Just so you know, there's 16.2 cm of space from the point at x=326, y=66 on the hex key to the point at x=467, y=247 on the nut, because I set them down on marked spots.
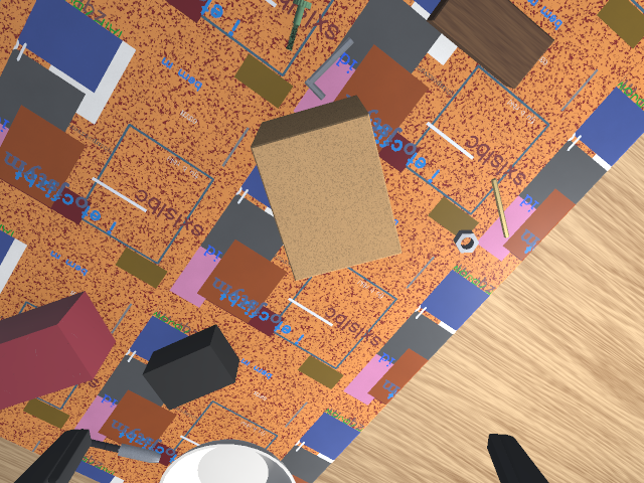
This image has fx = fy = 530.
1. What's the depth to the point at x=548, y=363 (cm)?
112.1 cm
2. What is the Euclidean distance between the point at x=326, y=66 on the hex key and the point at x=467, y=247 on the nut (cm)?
16.2 cm
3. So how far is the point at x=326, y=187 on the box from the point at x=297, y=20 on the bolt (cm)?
11 cm
